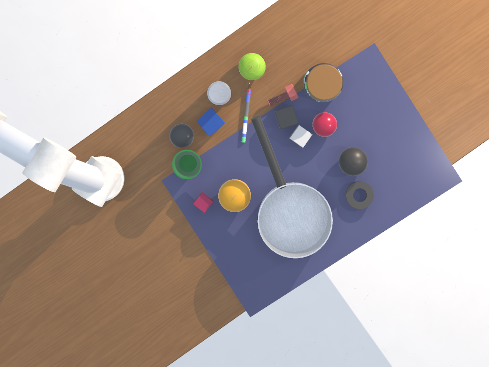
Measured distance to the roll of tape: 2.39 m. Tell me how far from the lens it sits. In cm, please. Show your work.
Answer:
Distance = 239.0 cm (from the question)
Answer: 239.0 cm
